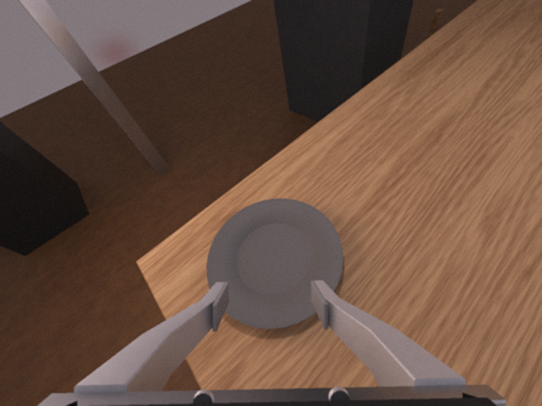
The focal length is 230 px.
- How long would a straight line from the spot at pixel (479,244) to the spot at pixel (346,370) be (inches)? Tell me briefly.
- I get 8.5 in.
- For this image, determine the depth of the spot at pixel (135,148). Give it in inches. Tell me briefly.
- It's about 74.6 in away.
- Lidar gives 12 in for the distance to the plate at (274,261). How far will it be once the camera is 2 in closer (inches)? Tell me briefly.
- It works out to 10 in.
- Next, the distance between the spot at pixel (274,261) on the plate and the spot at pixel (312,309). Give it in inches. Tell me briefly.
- I get 3 in.
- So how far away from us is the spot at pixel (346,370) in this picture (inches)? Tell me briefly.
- It's 8.9 in away.
